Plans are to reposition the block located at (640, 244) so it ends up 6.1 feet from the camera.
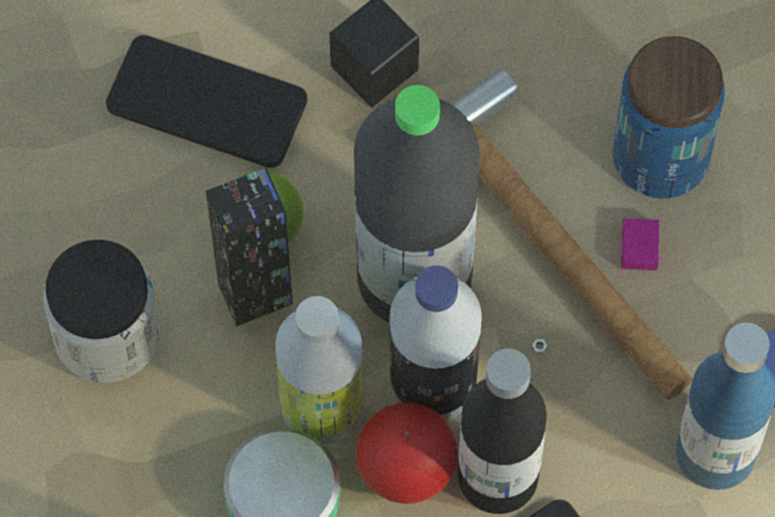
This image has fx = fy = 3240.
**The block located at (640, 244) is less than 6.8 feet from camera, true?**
No

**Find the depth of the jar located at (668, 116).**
It's roughly 7.8 feet from the lens.

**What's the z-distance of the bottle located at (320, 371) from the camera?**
Somewhere near 7.5 feet.

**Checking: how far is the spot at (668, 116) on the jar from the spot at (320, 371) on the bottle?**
Just about 1 foot.

